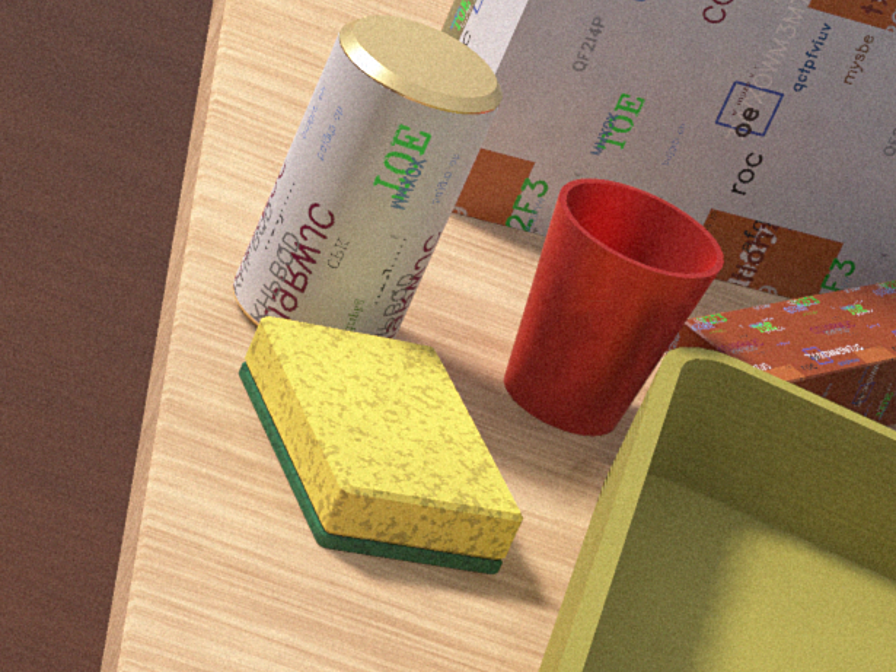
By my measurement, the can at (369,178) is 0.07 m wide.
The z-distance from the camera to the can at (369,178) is 1.74 m.
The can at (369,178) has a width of 0.07 m.
